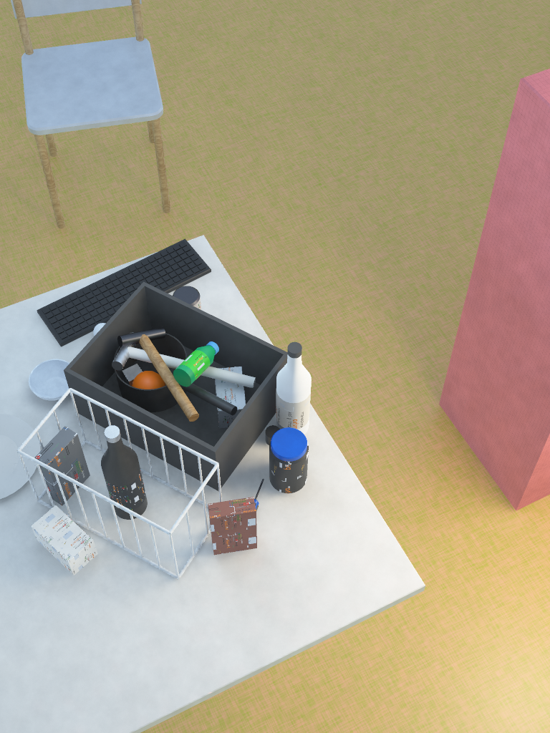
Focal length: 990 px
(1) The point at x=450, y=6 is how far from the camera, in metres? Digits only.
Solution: 4.29
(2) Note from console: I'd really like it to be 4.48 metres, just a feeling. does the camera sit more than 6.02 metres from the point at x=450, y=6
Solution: Nope
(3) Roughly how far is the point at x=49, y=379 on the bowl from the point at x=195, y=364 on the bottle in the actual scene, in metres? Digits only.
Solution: 0.41
